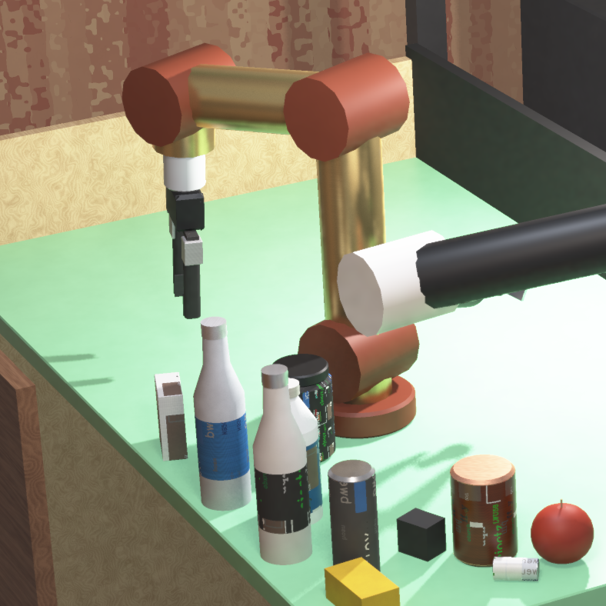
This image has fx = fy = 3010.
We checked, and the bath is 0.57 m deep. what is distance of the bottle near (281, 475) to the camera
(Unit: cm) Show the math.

Physical size ≈ 23.9 cm
Edges: (273, 364), (287, 565)
Apparent size = √((287 - 273)² + (565 - 364)²) = 201 px
Depth = focal length · physical size / apparent size = 3010 · 23.9 / 201 = 357.9 cm
